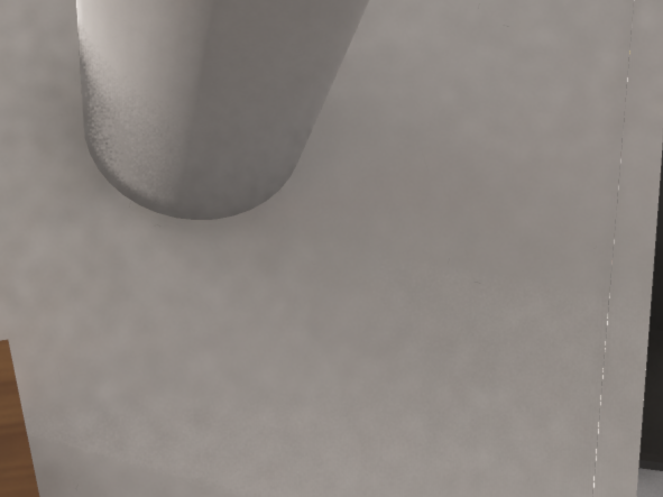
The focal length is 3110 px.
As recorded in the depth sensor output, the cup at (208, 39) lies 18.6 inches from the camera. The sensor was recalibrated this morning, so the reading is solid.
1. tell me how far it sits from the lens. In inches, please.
18.6 inches
